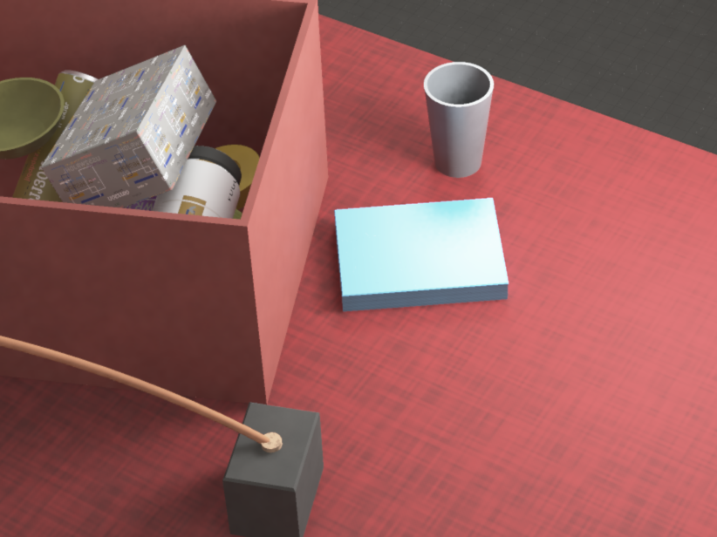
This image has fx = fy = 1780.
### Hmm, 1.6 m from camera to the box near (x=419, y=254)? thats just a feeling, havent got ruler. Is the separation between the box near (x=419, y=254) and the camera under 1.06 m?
No

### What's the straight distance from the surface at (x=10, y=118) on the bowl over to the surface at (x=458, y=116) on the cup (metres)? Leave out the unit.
0.42

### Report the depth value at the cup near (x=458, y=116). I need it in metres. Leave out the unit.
1.7

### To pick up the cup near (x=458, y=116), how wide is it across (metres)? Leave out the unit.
0.06

